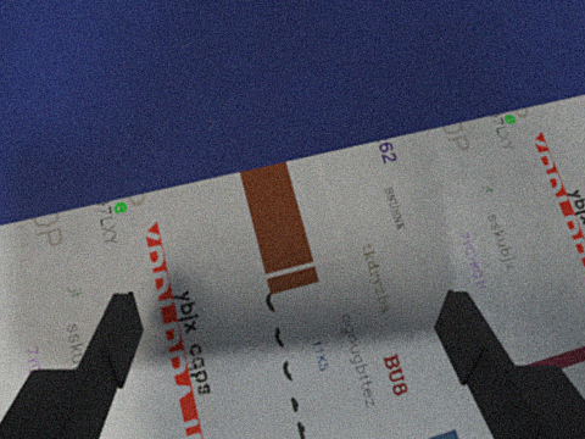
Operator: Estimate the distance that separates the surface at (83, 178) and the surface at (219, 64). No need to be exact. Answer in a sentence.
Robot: A string stretched from the surface at (83, 178) to the surface at (219, 64) would measure 8 centimeters.
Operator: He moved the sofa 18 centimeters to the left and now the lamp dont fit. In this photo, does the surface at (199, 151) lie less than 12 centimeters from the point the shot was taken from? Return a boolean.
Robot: false
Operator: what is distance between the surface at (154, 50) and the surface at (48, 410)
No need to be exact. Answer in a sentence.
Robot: Going straight from the surface at (154, 50) to the surface at (48, 410) covers 15 centimeters.
